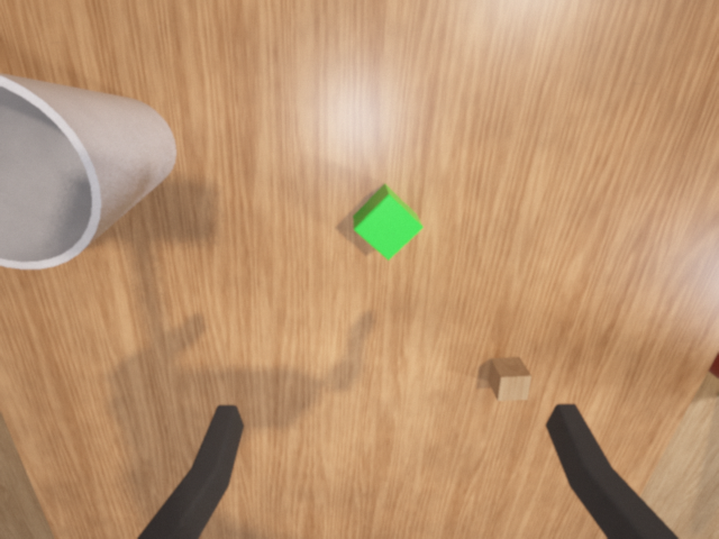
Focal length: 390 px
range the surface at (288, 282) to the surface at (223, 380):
9.8 centimetres.
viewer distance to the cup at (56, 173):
19.4 centimetres.
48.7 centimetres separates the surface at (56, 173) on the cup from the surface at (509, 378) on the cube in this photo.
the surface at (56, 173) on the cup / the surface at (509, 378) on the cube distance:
48.7 centimetres.
